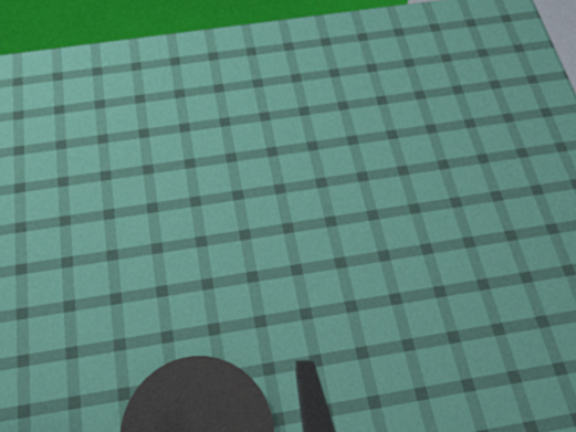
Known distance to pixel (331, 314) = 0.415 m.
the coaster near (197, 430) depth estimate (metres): 0.377
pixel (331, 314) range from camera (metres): 0.415
